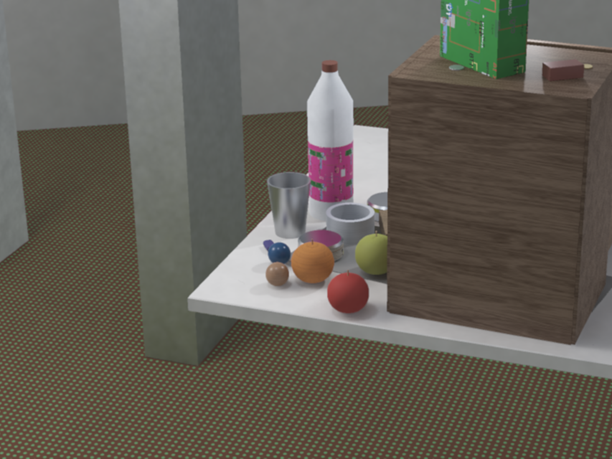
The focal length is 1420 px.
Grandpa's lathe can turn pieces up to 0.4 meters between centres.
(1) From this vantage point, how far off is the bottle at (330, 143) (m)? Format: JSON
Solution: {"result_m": 2.72}
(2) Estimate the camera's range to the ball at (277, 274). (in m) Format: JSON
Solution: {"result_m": 2.51}
